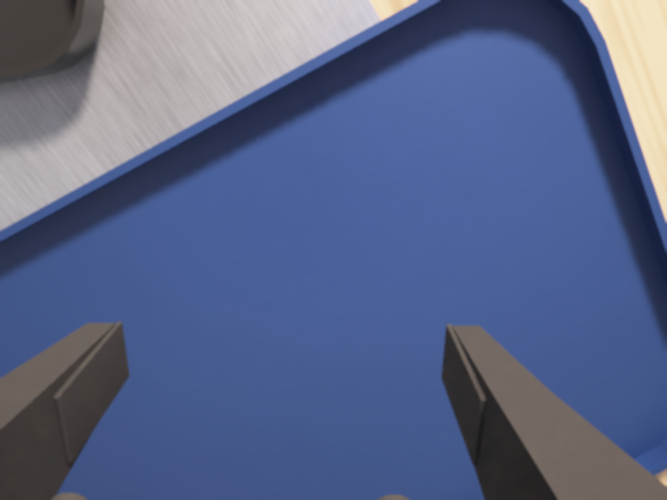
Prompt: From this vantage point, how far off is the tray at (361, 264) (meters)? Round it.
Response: roughly 0.19 metres

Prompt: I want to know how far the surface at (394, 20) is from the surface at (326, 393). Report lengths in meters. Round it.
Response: roughly 0.14 metres

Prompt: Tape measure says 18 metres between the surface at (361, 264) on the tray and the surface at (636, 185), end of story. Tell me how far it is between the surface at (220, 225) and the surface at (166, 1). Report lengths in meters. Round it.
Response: roughly 0.08 metres

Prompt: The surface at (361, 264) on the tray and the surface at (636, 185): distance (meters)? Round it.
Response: Roughly 0.1 metres. The 18 metres figure must have the wrong number or unit.

